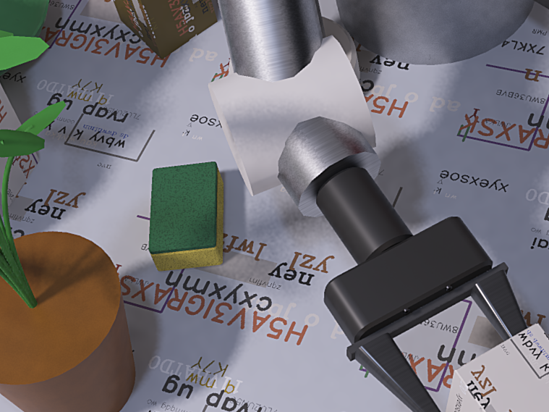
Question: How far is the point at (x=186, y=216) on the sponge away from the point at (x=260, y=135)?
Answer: 0.213 meters

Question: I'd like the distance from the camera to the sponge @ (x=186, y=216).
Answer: 1.157 meters

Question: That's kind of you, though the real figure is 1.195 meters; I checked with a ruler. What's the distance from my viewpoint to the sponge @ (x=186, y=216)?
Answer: 1.195 meters

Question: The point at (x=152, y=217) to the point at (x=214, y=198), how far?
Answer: 0.057 meters

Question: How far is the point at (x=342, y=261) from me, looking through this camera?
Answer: 1.181 meters

